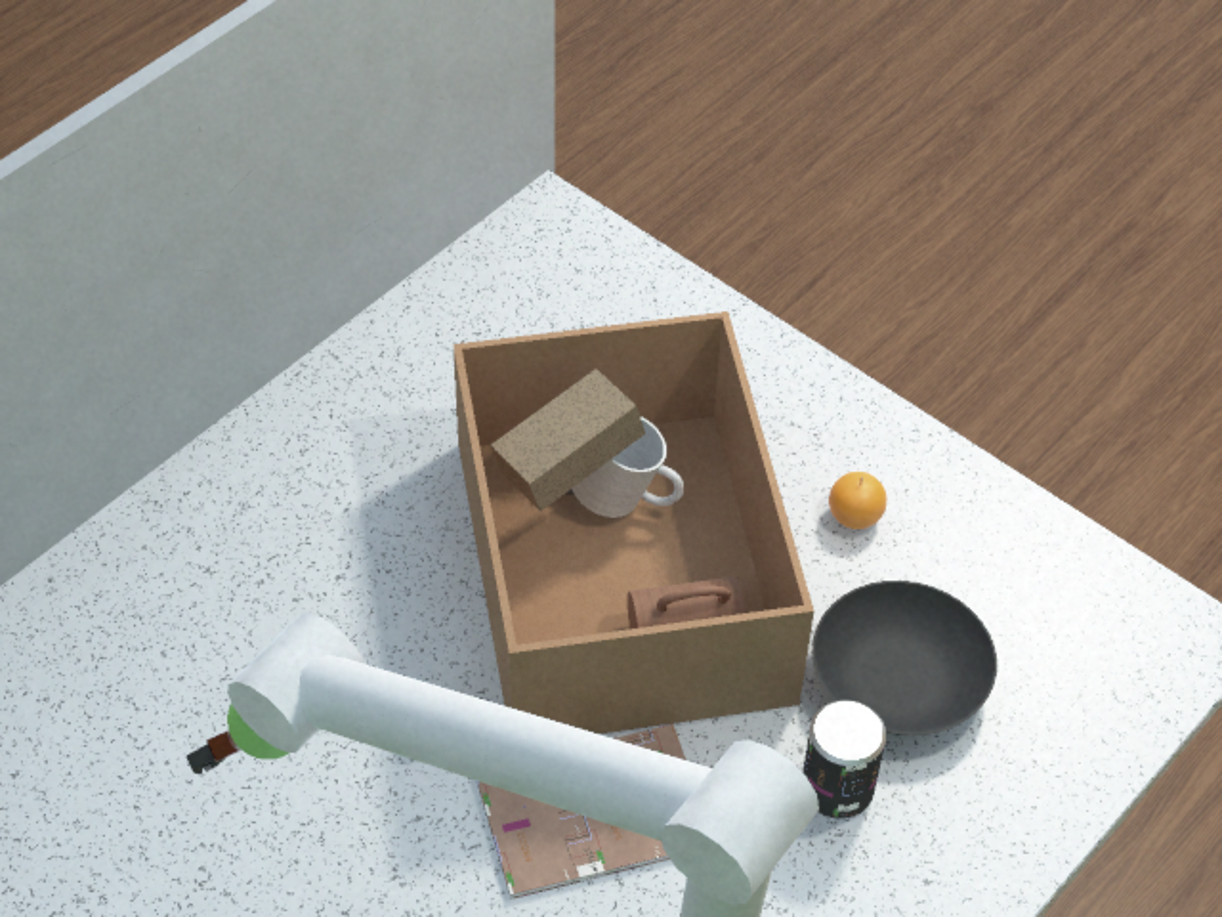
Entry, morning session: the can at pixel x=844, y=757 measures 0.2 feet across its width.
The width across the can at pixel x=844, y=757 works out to 0.2 feet.
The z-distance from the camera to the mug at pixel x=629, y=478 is 6.8 feet.
